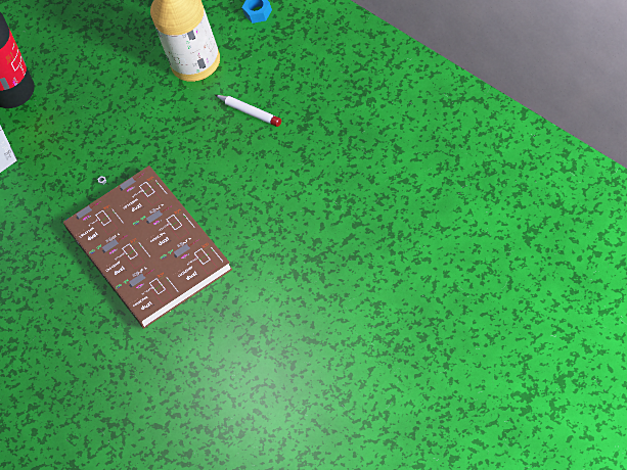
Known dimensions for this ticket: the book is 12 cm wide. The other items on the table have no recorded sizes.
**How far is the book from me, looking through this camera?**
254 cm

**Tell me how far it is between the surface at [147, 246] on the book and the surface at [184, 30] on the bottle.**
26 cm

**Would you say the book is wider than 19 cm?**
no

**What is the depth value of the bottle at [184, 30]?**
260 cm

